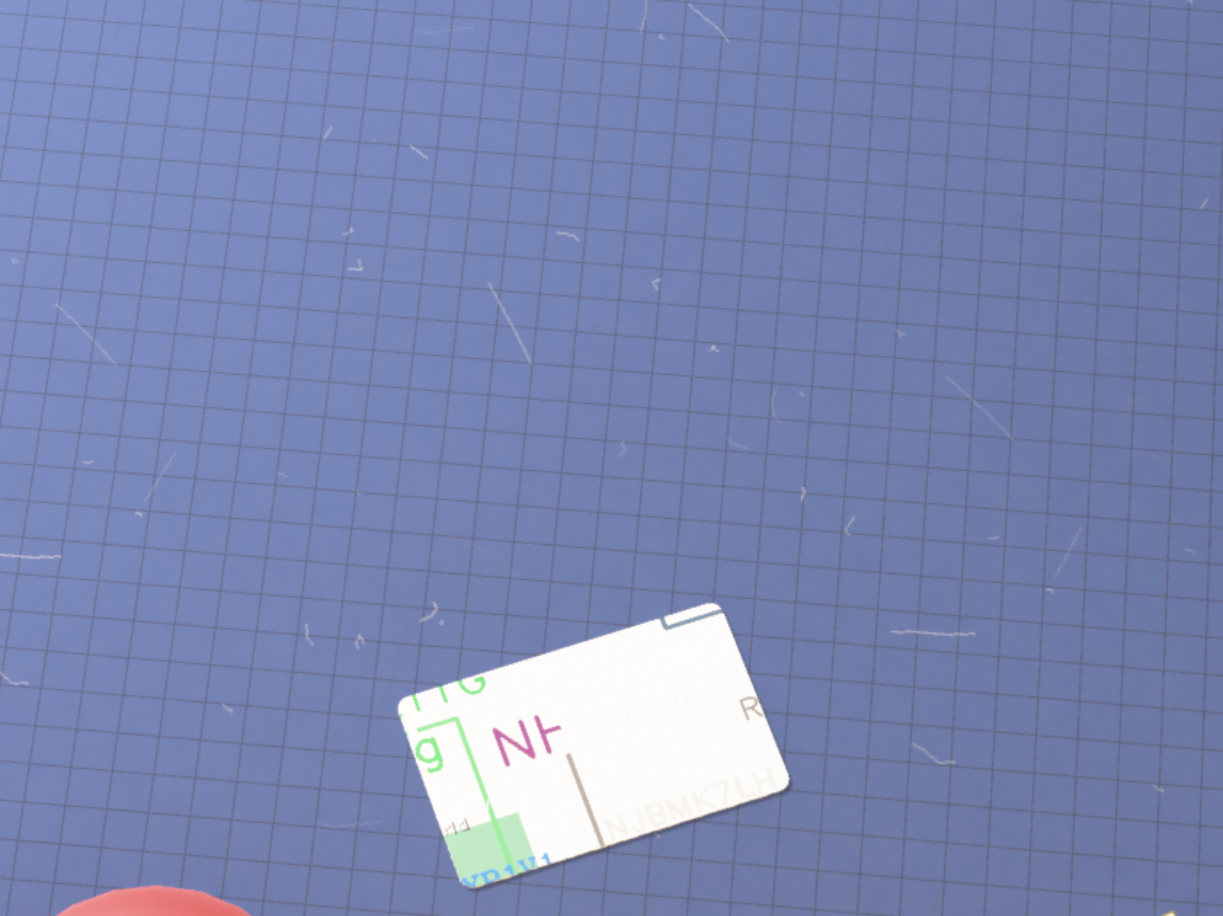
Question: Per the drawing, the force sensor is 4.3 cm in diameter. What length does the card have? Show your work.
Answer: Depth ≈ 118.1 cm
Edge pixels: (430, 796), (754, 693)
Size in the image = sqrt((754 - 430)^2 + (796 - 693)^2) = 340 px
Focal length ≈ 4740 px
Actual size = depth * size in the image / focal length = 118.1 * 340 / 4740 = 8.5 cm
